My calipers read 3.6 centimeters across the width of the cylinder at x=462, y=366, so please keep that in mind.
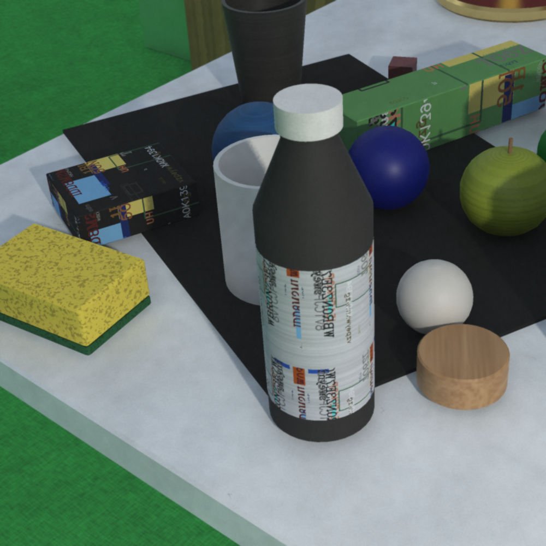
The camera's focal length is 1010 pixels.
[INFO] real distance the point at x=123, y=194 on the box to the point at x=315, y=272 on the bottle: 20 centimeters
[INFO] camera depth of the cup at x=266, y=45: 59.9 centimeters
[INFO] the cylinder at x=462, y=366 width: 3.6 centimeters
